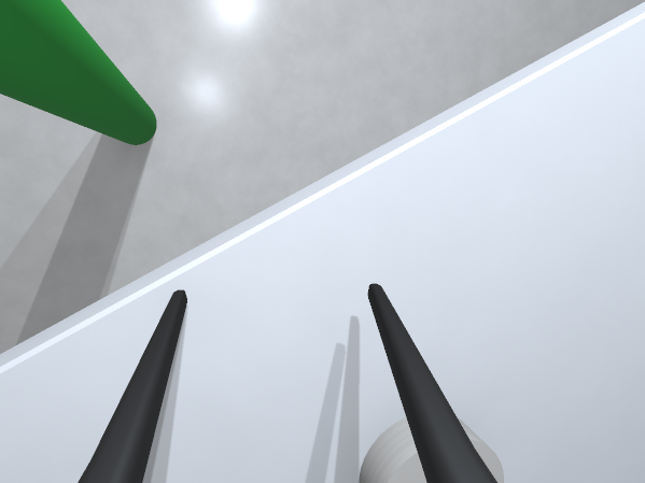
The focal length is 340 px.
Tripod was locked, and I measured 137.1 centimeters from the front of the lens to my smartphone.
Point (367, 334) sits 16.6 centimeters from the camera.
